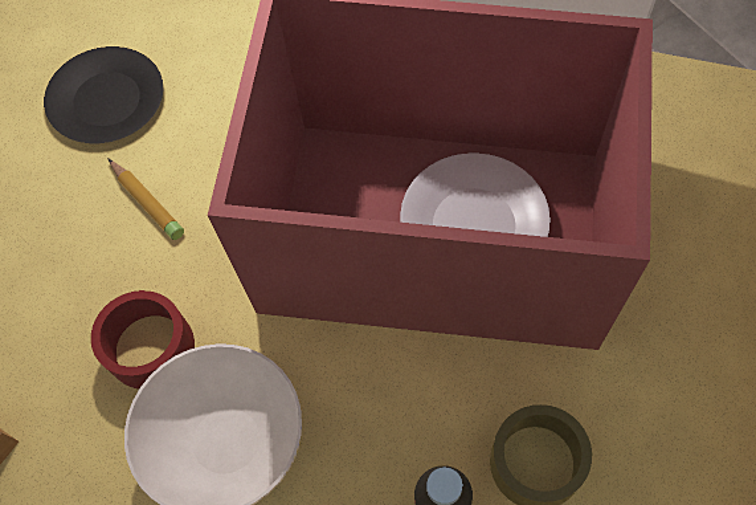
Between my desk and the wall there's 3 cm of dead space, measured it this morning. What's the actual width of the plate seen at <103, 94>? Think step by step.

Distance ≈ 100.1 cm
Edge pixels: (45, 94), (162, 94)
Apparent span = 162 − 45 = 117 px
Focal length ≈ 810 px
True span = distance × apparent span / focal length = 100.1 × 117 / 810 = 14.5 cm
